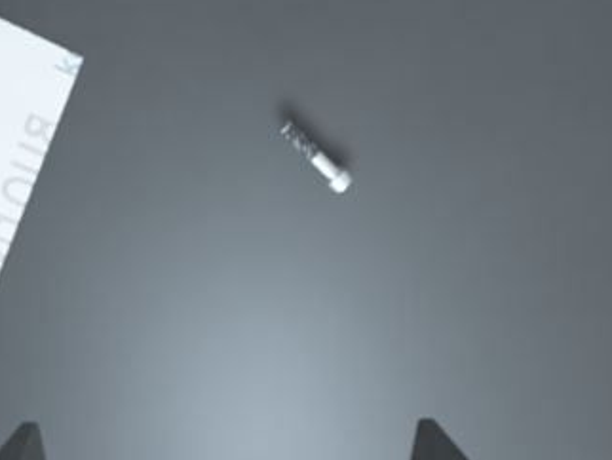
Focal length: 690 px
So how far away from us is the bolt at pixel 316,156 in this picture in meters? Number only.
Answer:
0.181
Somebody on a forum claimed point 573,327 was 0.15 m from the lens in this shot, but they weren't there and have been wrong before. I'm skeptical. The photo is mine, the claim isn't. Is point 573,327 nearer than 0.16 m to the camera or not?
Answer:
No.
